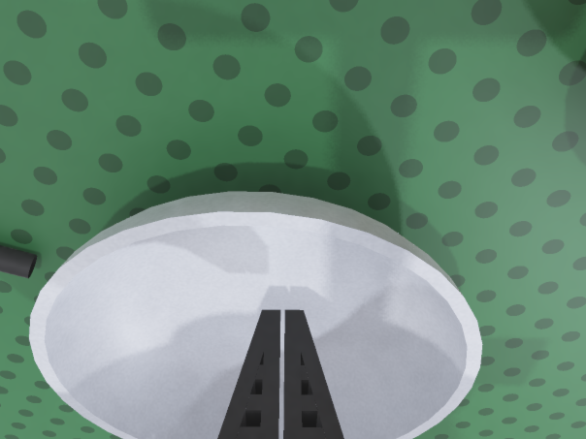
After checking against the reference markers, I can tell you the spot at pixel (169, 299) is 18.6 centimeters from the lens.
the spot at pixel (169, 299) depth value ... 18.6 centimeters.
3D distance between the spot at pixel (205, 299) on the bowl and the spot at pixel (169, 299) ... 1.2 centimeters.
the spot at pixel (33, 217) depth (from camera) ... 16.9 centimeters.
